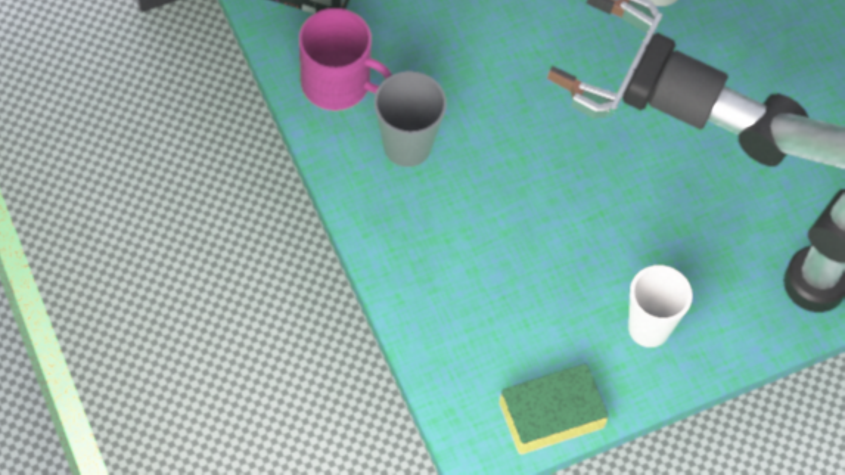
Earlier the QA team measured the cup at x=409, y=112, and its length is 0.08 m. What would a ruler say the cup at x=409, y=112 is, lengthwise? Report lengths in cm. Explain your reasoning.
Real size = 8.0 cm (from the question)
No estimate is needed, so the answer is 8.0 cm.
